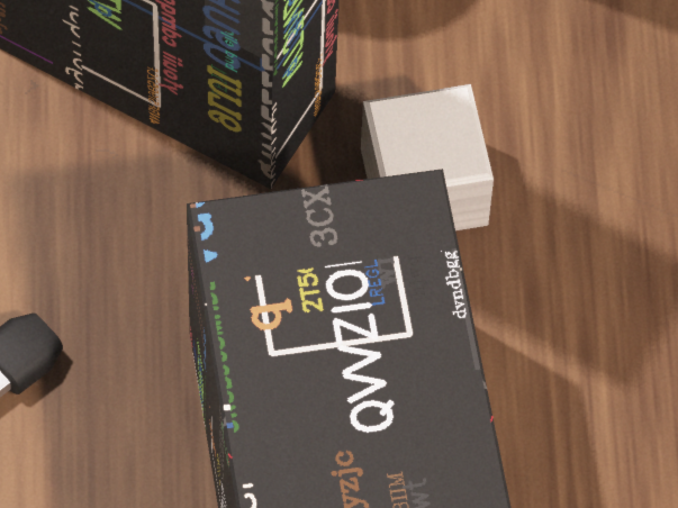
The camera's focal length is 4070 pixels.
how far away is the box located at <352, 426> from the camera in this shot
1 m

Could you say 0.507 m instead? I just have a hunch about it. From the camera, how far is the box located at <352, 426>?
1 m

